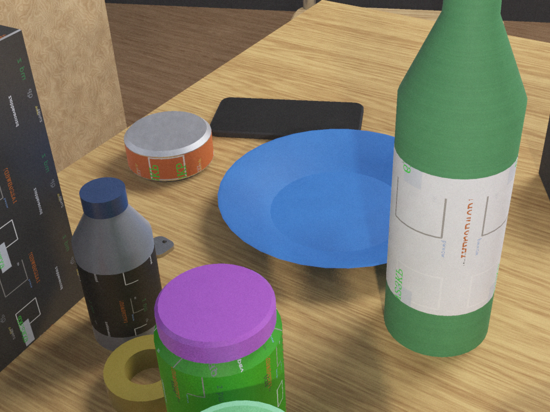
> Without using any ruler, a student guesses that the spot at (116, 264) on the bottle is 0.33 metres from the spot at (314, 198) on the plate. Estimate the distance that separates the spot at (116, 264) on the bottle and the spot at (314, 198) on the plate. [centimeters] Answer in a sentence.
As the crow flies, the spot at (116, 264) on the bottle to the spot at (314, 198) on the plate is 23.9 centimeters.
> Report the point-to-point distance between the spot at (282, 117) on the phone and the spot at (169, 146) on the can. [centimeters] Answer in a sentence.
As the crow flies, the spot at (282, 117) on the phone to the spot at (169, 146) on the can is 14.5 centimeters.
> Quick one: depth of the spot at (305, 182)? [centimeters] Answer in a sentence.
In camera coordinates, the spot at (305, 182) has a depth of 71.1 centimeters.
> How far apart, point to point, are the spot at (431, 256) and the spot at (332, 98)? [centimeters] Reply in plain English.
Straight-line distance, the spot at (431, 256) to the spot at (332, 98): 39.9 centimeters.
